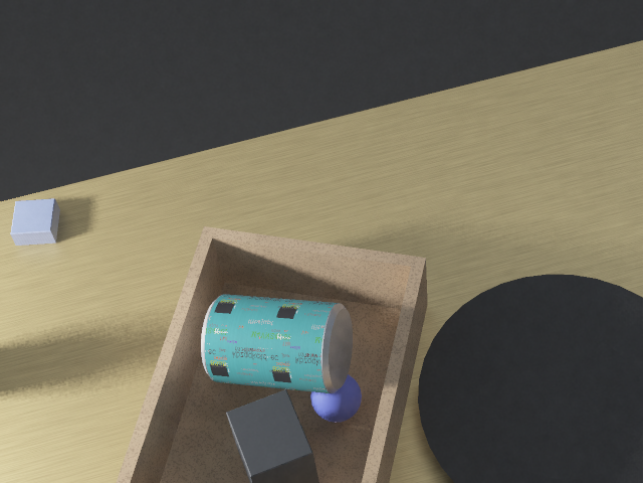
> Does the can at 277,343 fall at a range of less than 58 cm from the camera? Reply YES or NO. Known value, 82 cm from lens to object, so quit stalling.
NO
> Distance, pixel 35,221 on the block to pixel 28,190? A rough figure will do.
~73 cm
